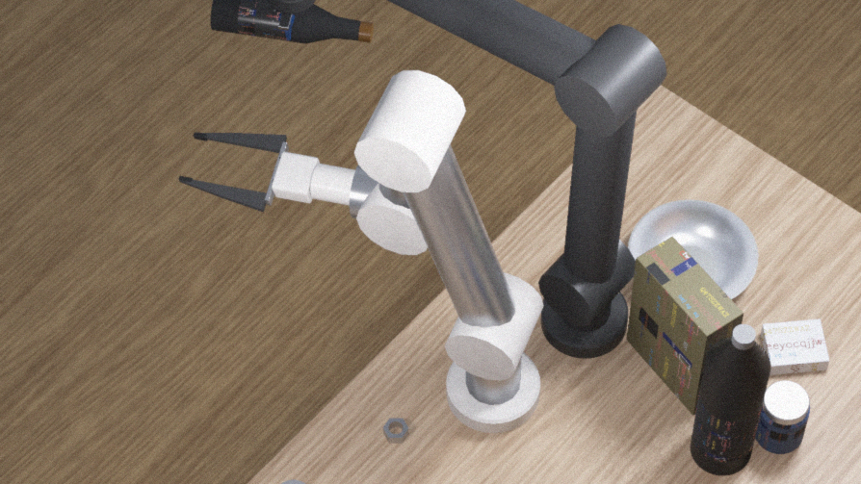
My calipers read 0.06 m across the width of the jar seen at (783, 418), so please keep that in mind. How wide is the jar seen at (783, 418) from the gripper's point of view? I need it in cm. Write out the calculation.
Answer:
True size = 6.0 cm, as given
Answer: 6.0 cm
